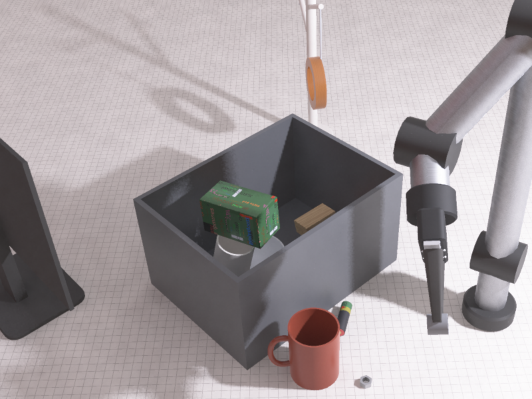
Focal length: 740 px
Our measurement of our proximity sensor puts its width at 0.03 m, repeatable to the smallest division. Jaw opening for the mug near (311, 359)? 0.11 m.
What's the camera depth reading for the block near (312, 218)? 1.43 m.
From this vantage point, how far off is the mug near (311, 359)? 1.22 m.
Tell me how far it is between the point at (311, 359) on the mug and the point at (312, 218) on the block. 0.31 m.
